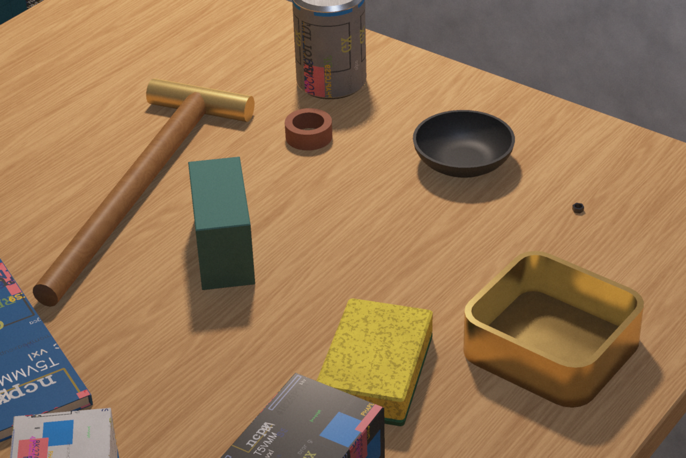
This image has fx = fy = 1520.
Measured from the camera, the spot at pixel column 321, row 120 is 5 ft away.
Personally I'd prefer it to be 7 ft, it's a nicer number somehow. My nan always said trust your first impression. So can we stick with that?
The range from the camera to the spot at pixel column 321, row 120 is 5 ft.
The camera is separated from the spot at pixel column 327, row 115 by 5 ft.
